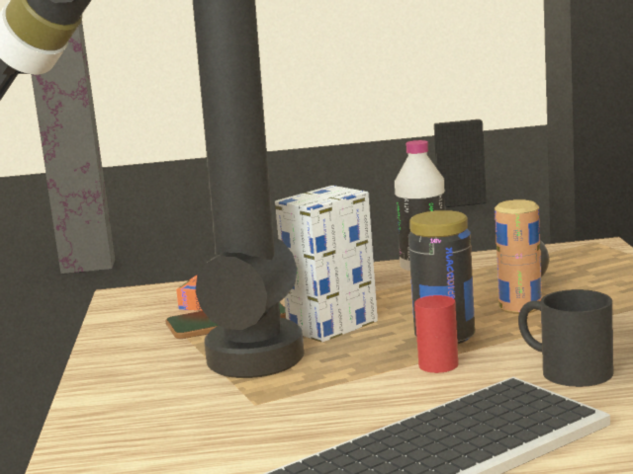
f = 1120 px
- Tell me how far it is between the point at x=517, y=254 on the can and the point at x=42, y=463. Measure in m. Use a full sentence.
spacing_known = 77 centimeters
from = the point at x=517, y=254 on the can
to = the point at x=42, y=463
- The segment joining the point at x=517, y=254 on the can and the point at x=42, y=463 has a length of 0.77 metres.
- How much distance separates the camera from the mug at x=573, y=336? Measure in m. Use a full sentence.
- In camera coordinates, the mug at x=573, y=336 has a depth of 1.446 metres.
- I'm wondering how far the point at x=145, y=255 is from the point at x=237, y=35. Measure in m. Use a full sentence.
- Taking depth into account, the point at x=237, y=35 and the point at x=145, y=255 are 3.89 metres apart.
